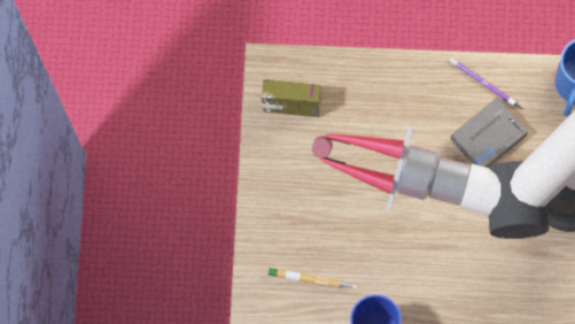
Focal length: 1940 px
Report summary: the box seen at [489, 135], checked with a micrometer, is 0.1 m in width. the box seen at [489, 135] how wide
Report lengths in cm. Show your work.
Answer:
Actual span ≈ 10.0 cm (as stated)
No estimate is needed, so the answer is 10.0 cm.
